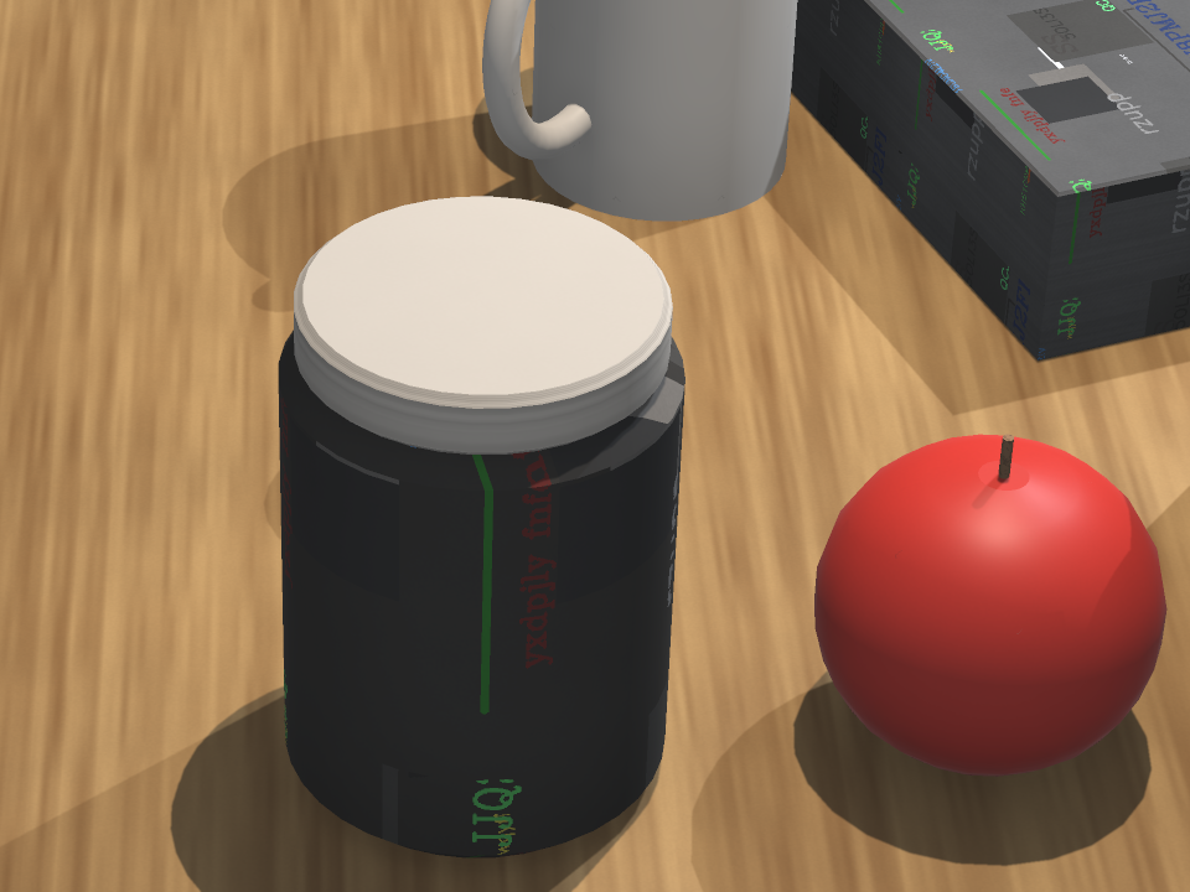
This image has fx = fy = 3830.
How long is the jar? 14.3 centimetres
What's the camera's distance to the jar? 78.3 centimetres
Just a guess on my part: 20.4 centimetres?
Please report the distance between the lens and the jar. 78.3 centimetres
